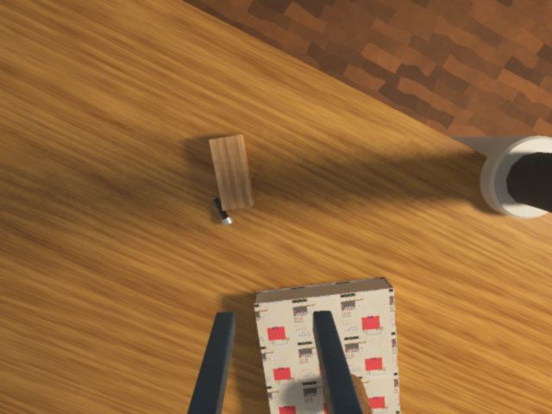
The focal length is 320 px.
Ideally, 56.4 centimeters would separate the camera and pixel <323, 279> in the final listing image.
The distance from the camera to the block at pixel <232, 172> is 33.9 centimeters.
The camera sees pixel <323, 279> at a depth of 38.9 centimeters.
